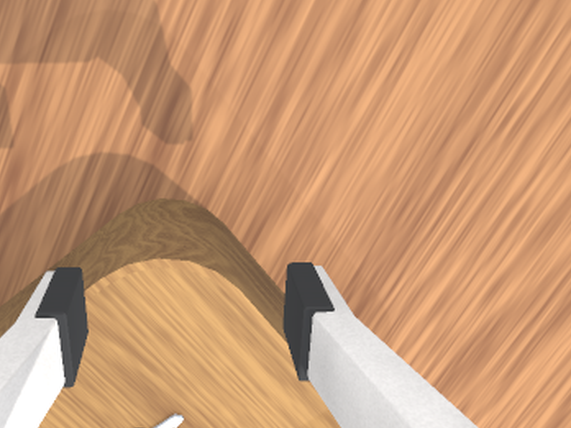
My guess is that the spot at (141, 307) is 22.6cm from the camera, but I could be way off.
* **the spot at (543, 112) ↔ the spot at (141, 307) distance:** 22.9cm
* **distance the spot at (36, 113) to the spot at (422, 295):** 22.9cm
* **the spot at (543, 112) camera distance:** 27.9cm
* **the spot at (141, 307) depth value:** 27.2cm
